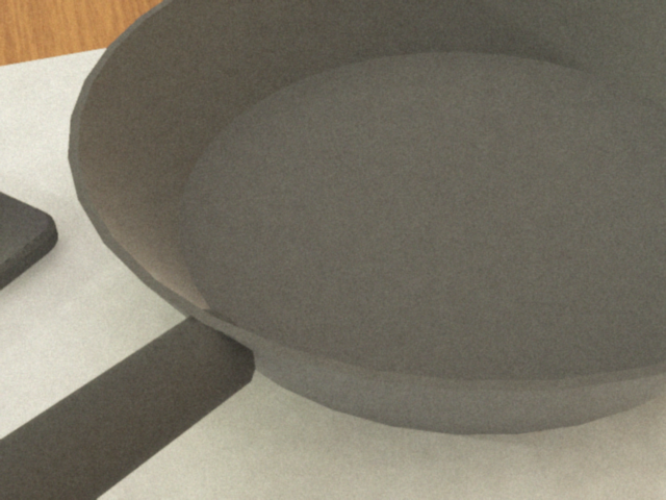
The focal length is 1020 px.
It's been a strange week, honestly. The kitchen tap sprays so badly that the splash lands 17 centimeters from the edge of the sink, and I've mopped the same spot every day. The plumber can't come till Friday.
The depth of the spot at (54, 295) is 31 centimeters.
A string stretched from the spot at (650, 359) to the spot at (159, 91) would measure 18 centimeters.
